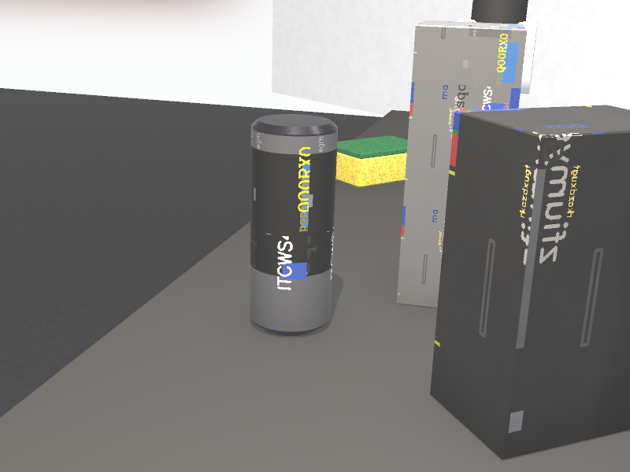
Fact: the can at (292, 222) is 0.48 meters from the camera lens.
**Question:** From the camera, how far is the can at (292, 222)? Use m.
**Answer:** 0.48 meters.

